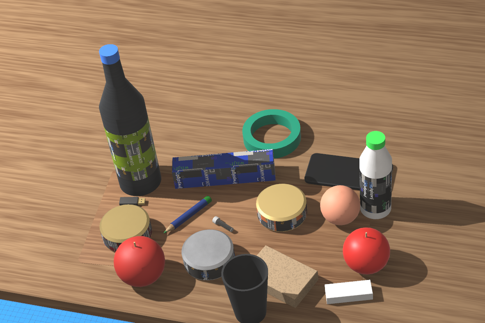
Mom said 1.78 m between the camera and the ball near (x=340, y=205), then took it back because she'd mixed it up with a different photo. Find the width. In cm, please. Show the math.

Depth ≈ 164.3 cm
Edge pixels: (320, 205), (360, 205)
Size in pixels = 360 - 320 = 40 px
Focal length ≈ 1000 px
Physical size = depth · size in pixels / focal length = 164.3 · 40 / 1000 = 6.6 cm
